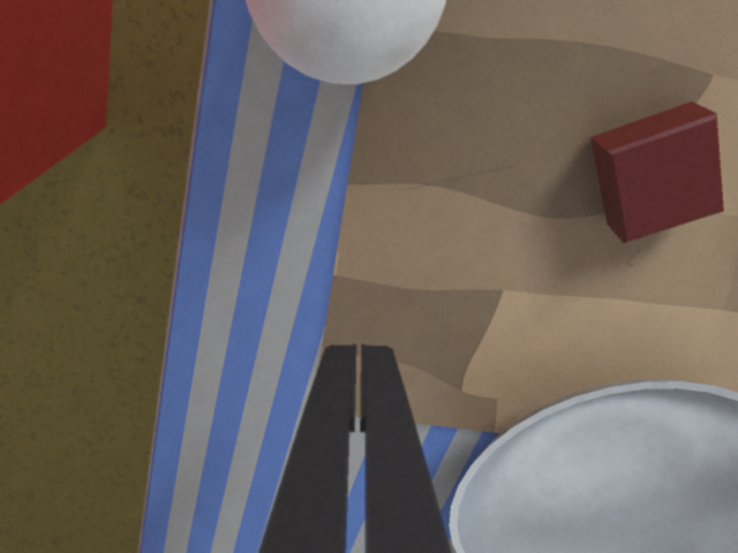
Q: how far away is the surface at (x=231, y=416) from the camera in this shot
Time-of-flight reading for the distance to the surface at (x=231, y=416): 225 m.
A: Roughly 225 millimeters. The 225 m figure must have the wrong number or unit.
